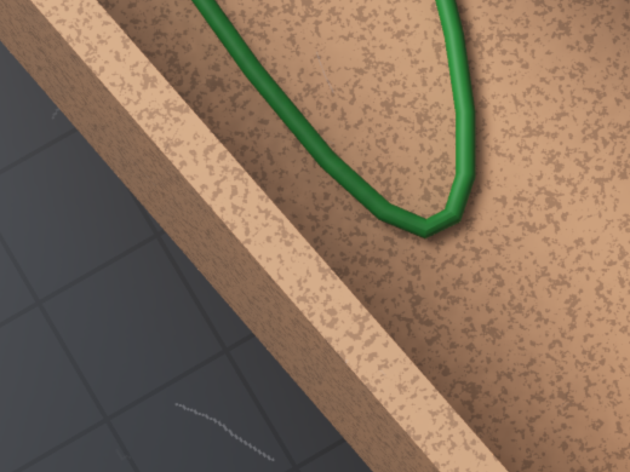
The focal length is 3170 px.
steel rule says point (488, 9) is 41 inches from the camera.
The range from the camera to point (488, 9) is 41 inches.
